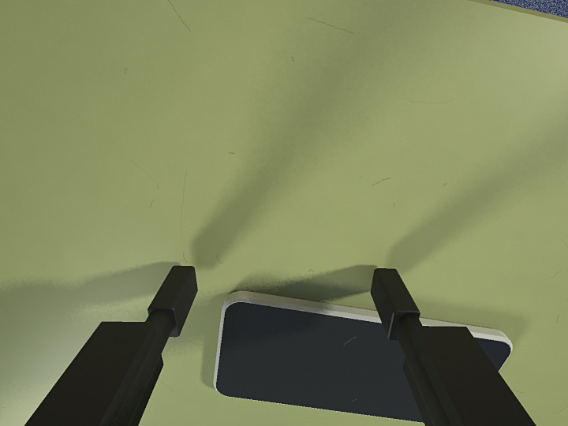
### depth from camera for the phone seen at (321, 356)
166 millimeters.

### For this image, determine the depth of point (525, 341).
170 millimeters.

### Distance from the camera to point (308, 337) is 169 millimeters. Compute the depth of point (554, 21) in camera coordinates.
113 millimeters.

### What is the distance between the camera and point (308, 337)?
169 millimeters.

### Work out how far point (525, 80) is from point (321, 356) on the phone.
167 millimeters.

